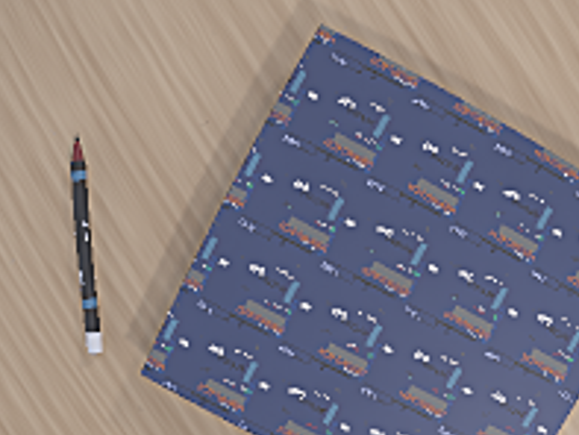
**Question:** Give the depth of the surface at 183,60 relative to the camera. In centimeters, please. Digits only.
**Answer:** 42.5

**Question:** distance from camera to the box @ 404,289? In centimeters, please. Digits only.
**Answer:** 38.5

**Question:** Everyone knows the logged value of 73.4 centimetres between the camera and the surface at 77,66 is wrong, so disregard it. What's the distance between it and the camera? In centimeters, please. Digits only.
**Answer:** 43.2

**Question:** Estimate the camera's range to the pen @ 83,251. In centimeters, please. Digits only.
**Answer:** 42.5

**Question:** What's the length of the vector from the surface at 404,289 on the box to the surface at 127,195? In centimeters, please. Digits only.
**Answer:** 18

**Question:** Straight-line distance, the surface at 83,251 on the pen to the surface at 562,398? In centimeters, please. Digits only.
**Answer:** 30.4

